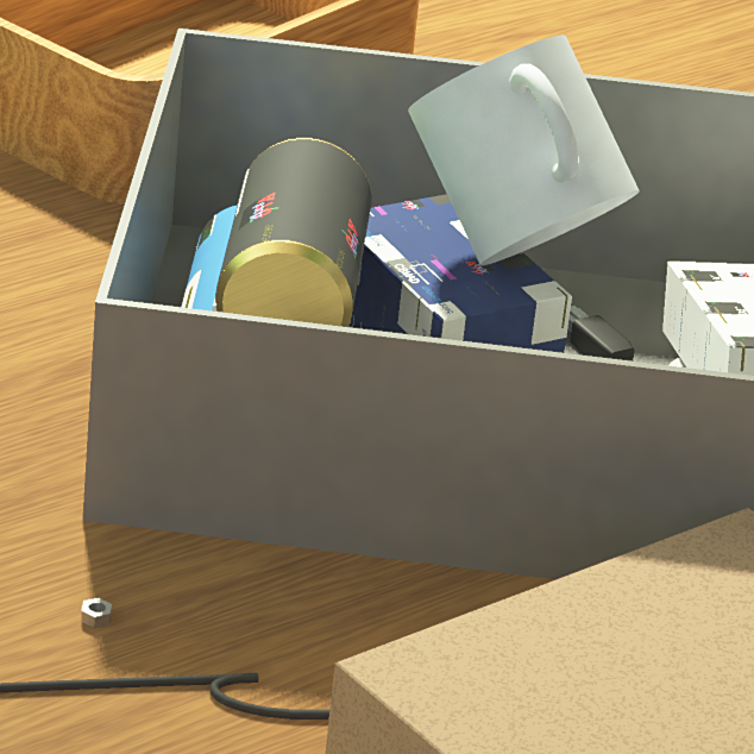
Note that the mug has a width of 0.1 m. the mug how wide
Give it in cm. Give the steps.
Real size: about 10.0 cm (given)
There's nothing to calculate: the width is 10.0 cm.
